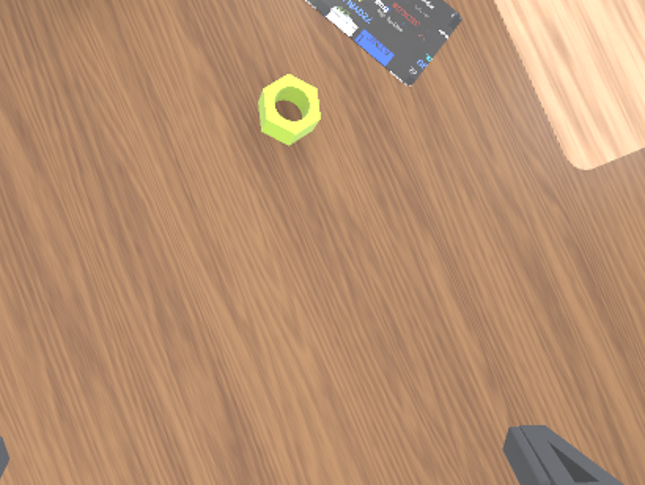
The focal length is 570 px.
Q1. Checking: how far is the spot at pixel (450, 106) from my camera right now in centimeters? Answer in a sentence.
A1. The spot at pixel (450, 106) sits 31 cm from the camera.

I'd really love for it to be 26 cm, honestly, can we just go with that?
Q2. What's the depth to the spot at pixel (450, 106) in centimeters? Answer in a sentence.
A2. The camera sees the spot at pixel (450, 106) at a depth of 31 cm.

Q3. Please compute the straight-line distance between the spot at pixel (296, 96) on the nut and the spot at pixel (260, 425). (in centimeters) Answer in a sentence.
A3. Measured in 3D, the distance from the spot at pixel (296, 96) on the nut to the spot at pixel (260, 425) is 15 cm.

